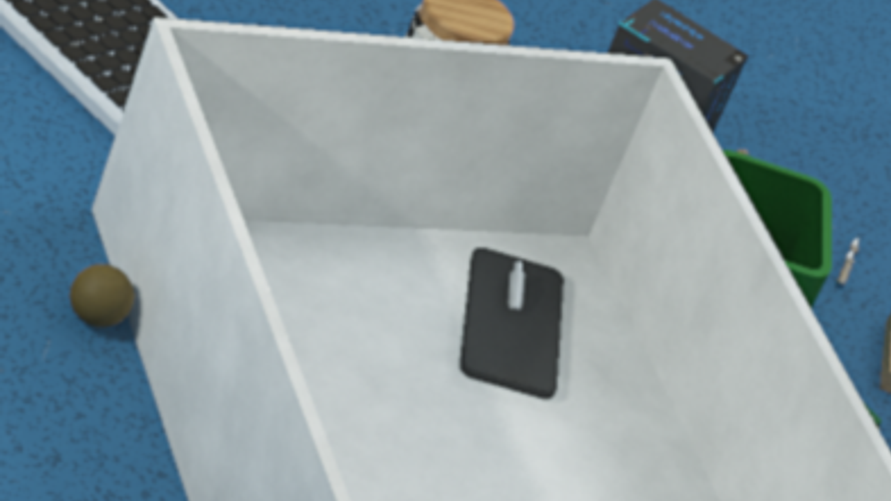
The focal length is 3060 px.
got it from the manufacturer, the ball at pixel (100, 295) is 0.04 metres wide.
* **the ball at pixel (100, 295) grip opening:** 0.04 metres.
